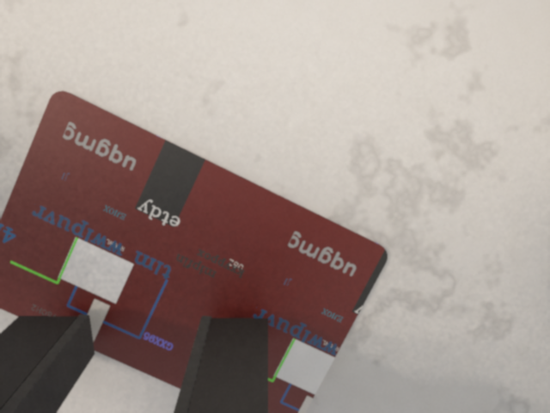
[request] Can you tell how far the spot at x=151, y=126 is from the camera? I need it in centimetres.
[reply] 8.8
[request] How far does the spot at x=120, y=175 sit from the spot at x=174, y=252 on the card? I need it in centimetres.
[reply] 2.2
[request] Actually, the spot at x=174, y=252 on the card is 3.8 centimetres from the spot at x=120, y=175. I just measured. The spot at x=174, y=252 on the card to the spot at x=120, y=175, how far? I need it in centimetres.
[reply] 3.8
